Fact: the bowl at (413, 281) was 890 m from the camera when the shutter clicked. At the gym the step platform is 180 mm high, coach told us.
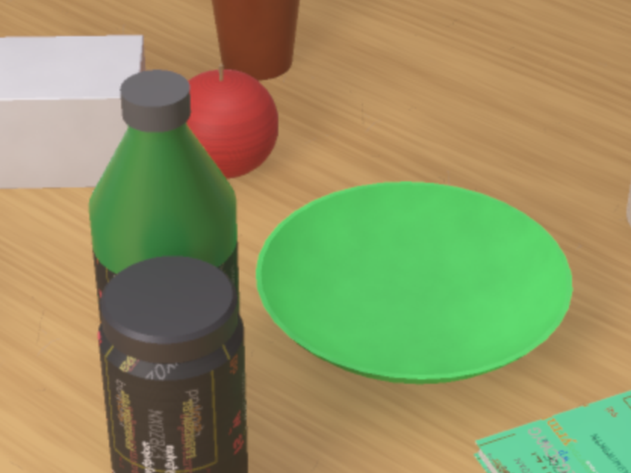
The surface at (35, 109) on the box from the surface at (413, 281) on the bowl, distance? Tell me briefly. Just about 245 mm.
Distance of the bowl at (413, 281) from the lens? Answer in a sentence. About 891 mm, going by the photo. Is 890 m a typo?
